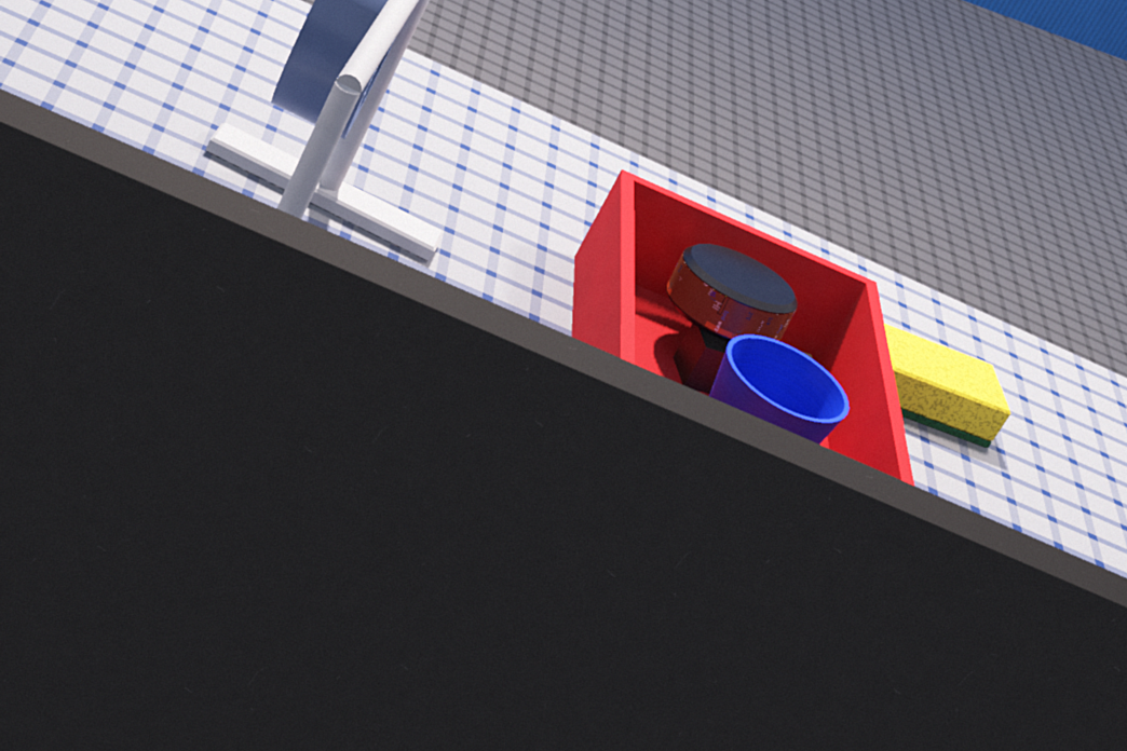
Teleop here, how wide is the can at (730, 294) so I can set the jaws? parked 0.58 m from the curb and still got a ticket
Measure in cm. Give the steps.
Depth ≈ 159.2 cm
Opposite edges: (676, 268), (787, 324)
Apparent size = √((787 - 676)² + (324 - 268)²) = 124 px
Focal length ≈ 2400 px
Actual size = depth · apparent size / focal length = 159.2 · 124 / 2400 = 8.2 cm
